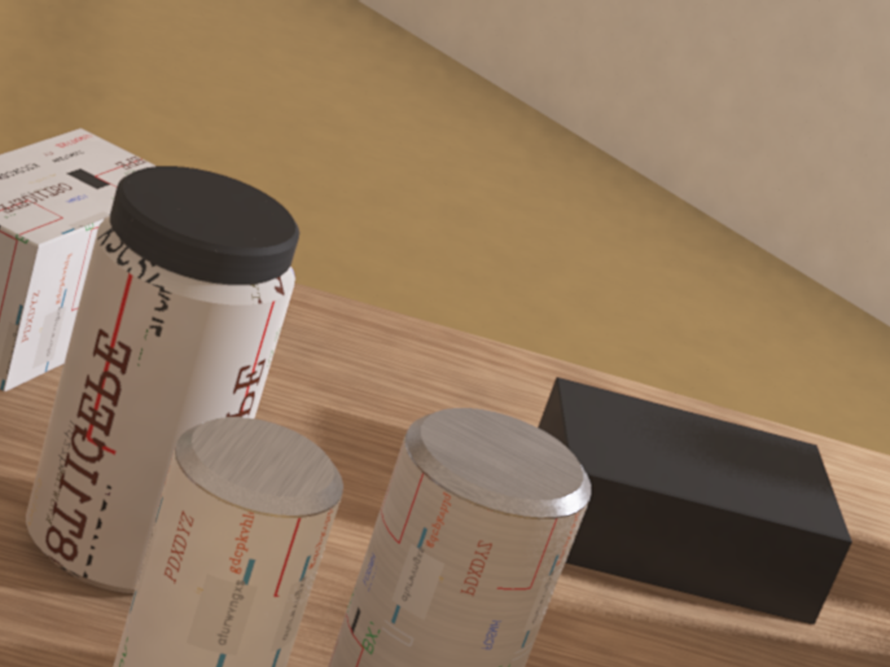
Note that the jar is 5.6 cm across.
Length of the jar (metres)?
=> 0.125 meters
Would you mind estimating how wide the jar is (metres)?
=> 0.056 meters
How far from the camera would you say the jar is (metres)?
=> 0.611 meters
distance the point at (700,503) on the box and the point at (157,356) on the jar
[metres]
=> 0.211 meters
